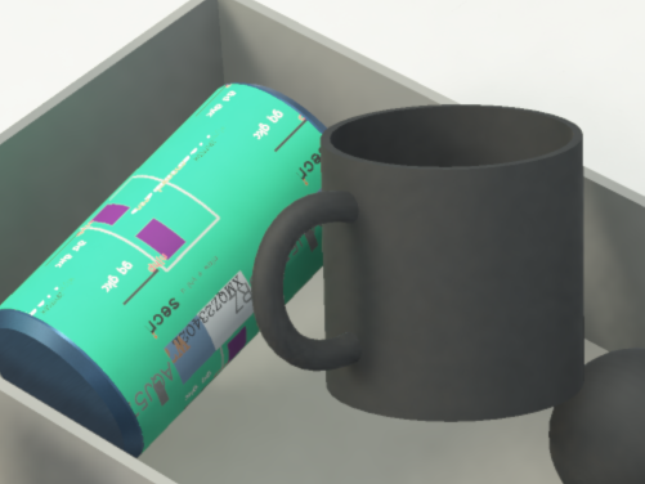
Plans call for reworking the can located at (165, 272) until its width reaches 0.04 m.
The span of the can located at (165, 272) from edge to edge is 0.06 m.
